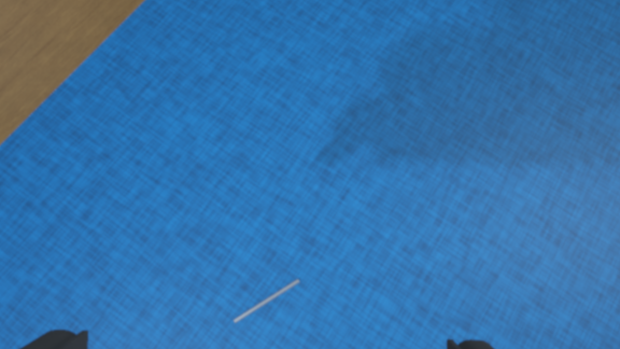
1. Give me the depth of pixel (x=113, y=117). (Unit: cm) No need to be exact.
Roughly 40 centimetres
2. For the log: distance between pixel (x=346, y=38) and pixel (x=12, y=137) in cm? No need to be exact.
Roughly 34 centimetres
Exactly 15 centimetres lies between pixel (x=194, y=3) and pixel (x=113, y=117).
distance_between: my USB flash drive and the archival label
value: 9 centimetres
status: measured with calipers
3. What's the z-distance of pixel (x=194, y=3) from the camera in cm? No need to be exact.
Roughly 45 centimetres
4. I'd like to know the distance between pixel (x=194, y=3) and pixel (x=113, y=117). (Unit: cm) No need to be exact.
15 centimetres
